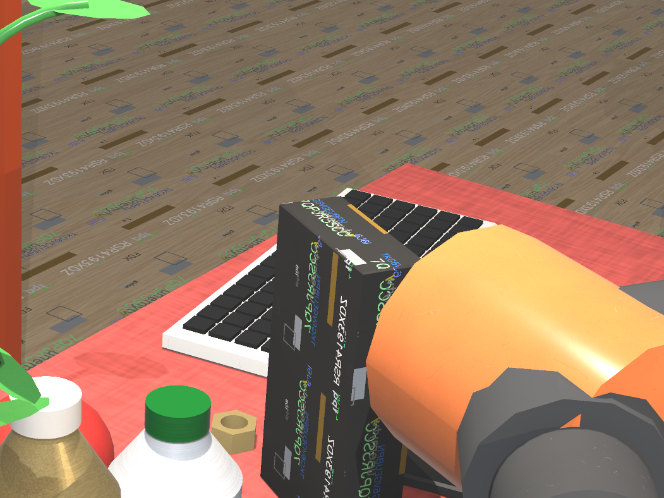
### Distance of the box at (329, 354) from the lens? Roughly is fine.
84 cm

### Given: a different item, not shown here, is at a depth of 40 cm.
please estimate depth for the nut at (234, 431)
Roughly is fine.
96 cm

